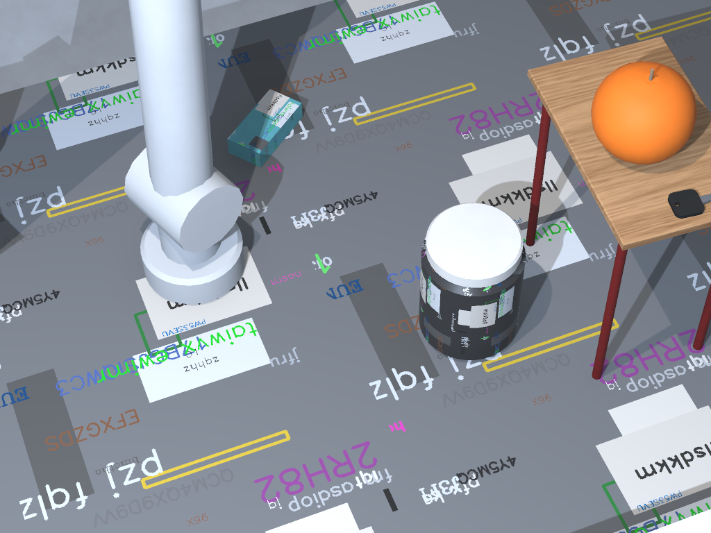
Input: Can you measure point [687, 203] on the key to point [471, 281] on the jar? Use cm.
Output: Approximately 18.2 centimeters
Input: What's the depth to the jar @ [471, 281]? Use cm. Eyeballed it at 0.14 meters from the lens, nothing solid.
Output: Approximately 122.7 centimeters
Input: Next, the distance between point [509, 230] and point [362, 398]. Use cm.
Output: Approximately 18.7 centimeters
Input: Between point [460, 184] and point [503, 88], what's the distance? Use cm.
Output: Approximately 12.8 centimeters
